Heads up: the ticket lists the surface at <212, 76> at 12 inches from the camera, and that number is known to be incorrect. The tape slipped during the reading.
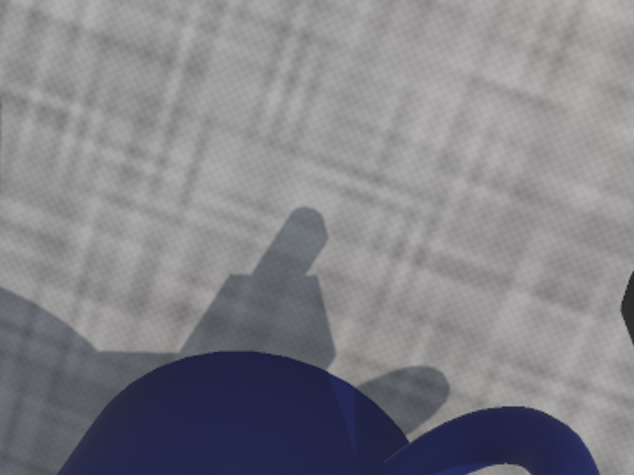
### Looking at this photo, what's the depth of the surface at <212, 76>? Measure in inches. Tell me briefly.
About 6.9 inches from the camera.

